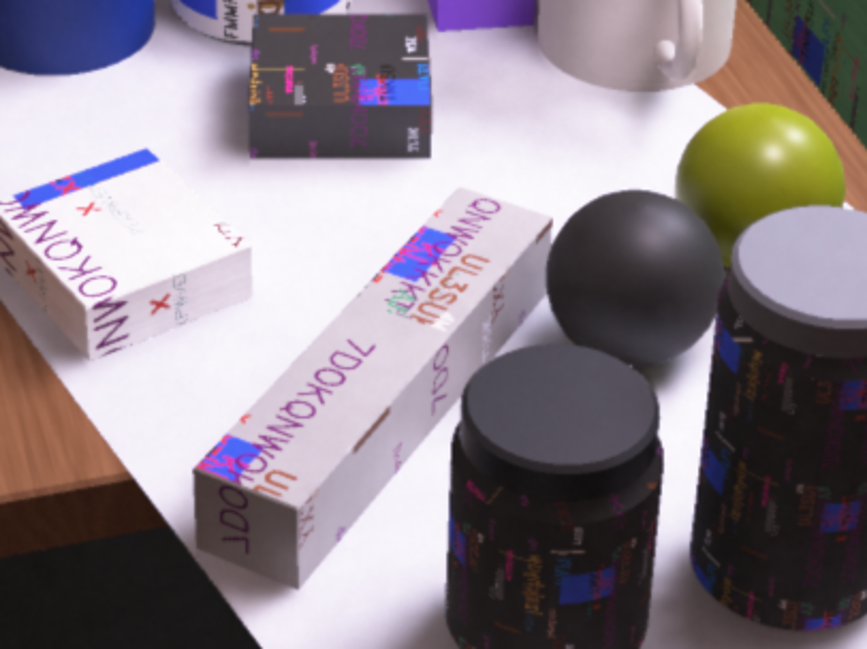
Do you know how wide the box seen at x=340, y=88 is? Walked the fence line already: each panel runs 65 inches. 3 inches, roughly.
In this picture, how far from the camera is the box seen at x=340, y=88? I'd say 40.4 inches.
